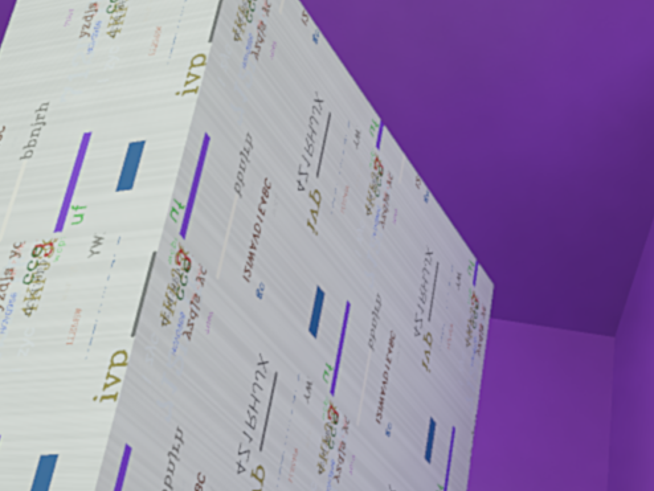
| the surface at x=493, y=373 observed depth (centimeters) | 54.4 |
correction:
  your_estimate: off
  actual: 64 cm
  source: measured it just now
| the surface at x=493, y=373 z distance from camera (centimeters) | 64 |
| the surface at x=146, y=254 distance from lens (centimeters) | 35 |
